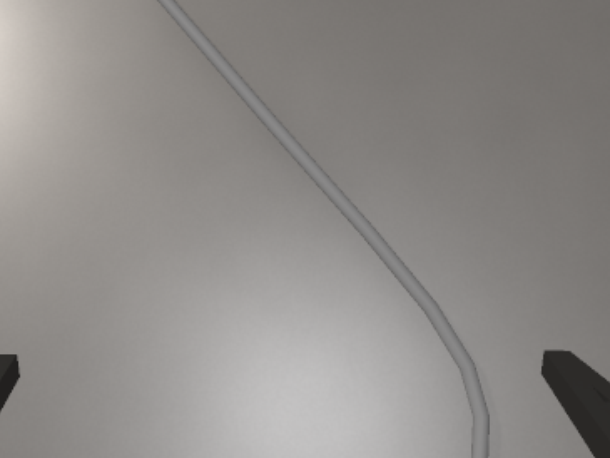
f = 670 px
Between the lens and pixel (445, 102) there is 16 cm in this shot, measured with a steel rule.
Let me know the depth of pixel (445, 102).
Using the given value, 16 cm.
